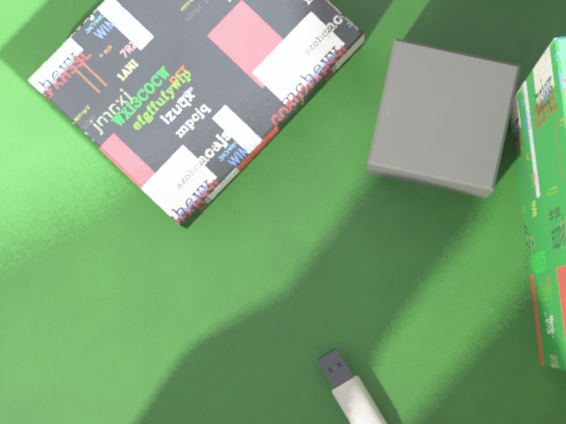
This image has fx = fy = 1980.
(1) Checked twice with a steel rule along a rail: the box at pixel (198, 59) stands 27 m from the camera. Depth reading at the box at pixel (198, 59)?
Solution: It looks closer to 26.6 in, so I'd double-check that 27 m.
